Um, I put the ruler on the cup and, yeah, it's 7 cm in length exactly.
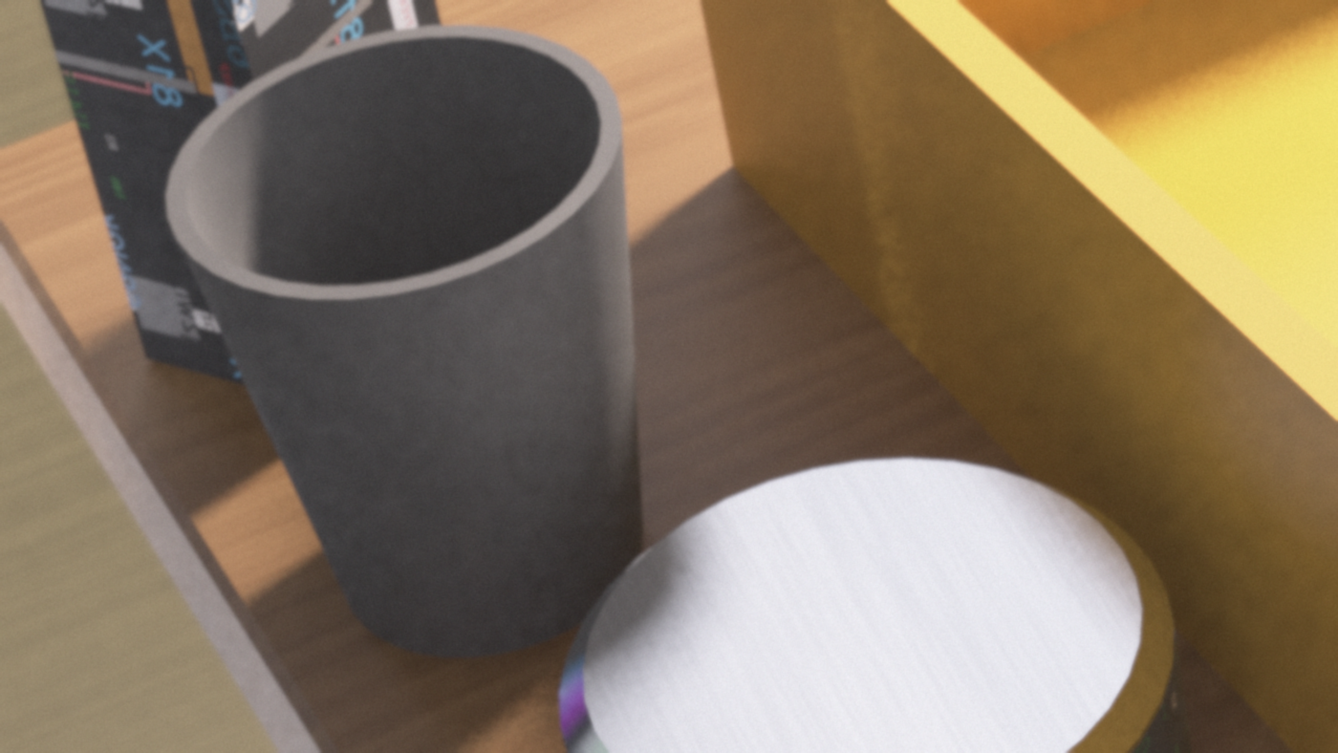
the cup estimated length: 7 cm
